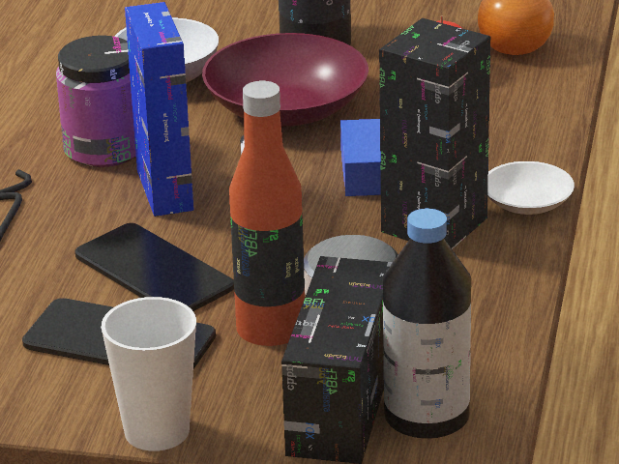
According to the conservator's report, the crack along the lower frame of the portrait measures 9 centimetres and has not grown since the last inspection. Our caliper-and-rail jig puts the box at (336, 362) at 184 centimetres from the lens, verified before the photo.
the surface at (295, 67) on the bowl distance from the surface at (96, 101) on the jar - 28 centimetres
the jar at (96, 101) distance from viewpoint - 227 centimetres
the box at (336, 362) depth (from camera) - 184 centimetres
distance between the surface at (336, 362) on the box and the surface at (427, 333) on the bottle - 8 centimetres
